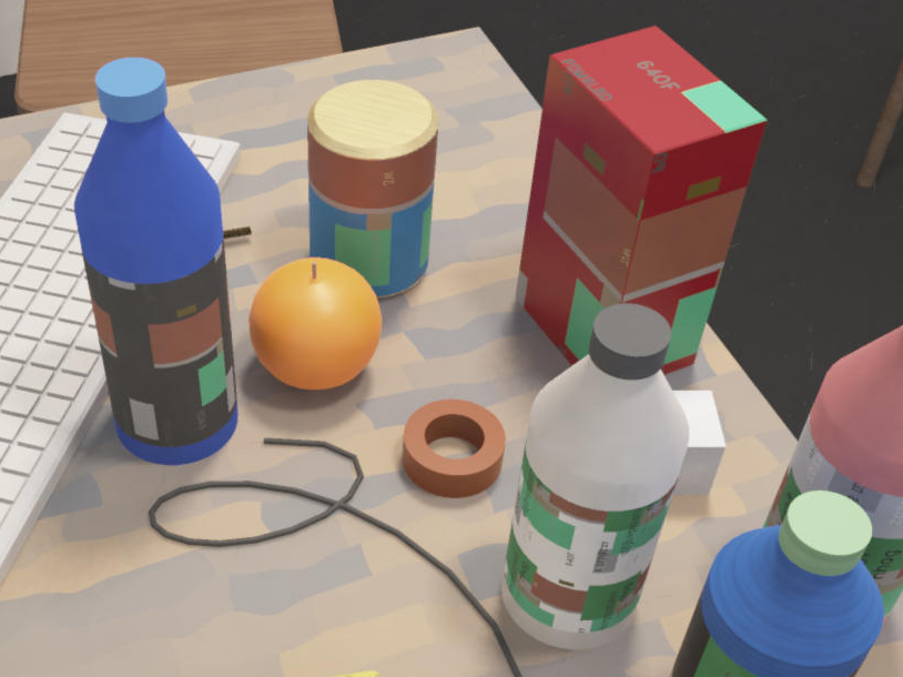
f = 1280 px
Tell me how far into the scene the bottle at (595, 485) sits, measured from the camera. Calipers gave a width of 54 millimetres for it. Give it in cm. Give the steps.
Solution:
Real size = 5.4 cm (your figure)
Endpoints: (523, 453), (670, 498)
Size in pixels = sqrt((670 - 523)^2 + (498 - 453)^2) = 154 px
Depth = focal length * real size / size in pixels = 1280 * 5.4 / 154 = 44.9 cm
